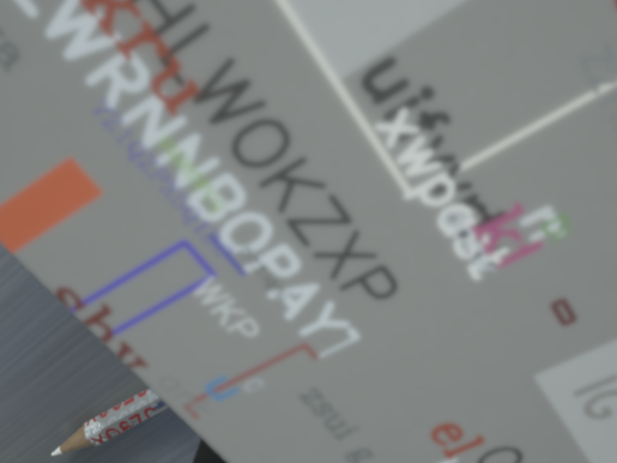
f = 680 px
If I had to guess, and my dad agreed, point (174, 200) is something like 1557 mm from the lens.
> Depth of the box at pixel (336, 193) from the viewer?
About 50 mm.
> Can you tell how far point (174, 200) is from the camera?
About 51 mm.
